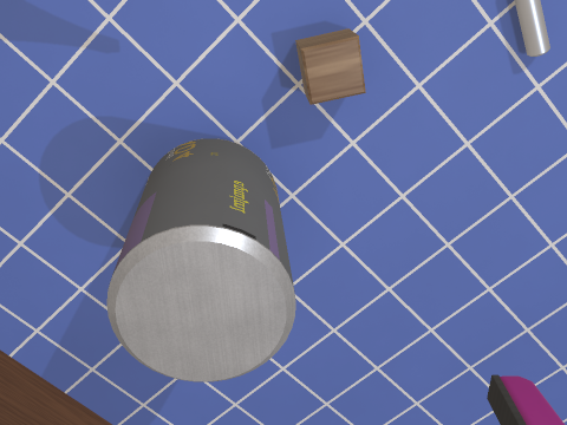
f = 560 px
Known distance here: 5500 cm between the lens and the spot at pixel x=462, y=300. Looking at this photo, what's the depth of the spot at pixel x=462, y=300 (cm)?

It looks closer to 35.6 cm, so I'd double-check that 5500 cm.

